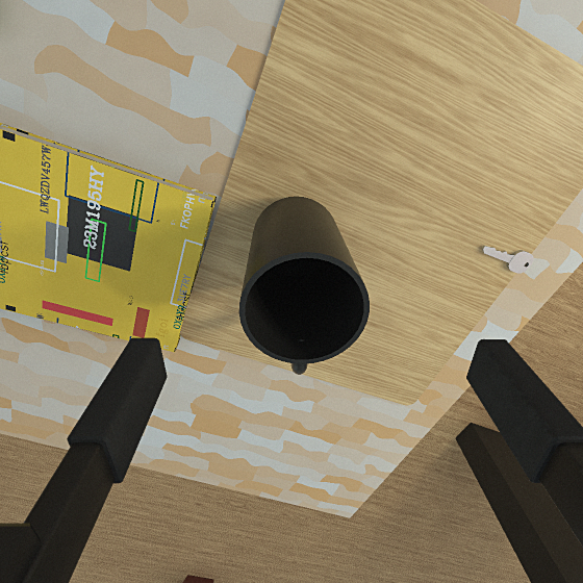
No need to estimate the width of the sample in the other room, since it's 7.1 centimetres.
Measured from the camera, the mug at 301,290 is 26.9 centimetres away.
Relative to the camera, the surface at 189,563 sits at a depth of 215.9 centimetres.
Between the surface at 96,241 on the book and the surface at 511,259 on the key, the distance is 32.9 centimetres.
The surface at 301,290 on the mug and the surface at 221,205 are 8.8 centimetres apart.
